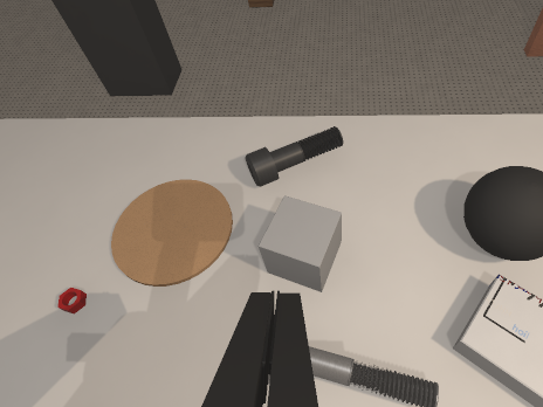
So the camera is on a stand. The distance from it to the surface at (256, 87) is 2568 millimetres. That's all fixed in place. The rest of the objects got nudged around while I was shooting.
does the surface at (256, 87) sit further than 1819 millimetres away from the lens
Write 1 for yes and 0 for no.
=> 1
